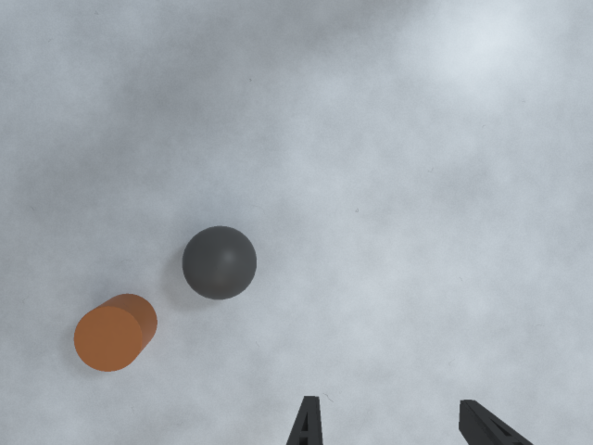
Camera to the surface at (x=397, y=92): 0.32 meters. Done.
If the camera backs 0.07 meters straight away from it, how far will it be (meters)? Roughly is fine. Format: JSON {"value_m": 0.39}
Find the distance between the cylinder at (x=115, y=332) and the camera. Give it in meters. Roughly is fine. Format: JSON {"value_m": 0.27}
